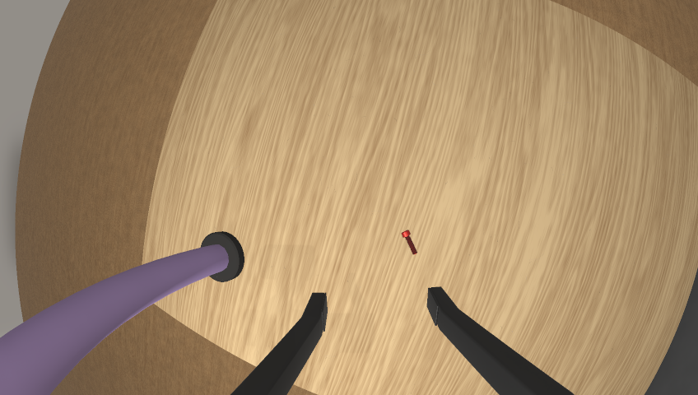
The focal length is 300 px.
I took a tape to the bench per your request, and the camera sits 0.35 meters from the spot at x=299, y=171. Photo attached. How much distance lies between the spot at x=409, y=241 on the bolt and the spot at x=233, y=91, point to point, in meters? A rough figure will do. 0.3
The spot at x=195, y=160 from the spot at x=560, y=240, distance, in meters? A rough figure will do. 0.49
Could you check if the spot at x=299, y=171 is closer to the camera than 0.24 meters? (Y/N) N.
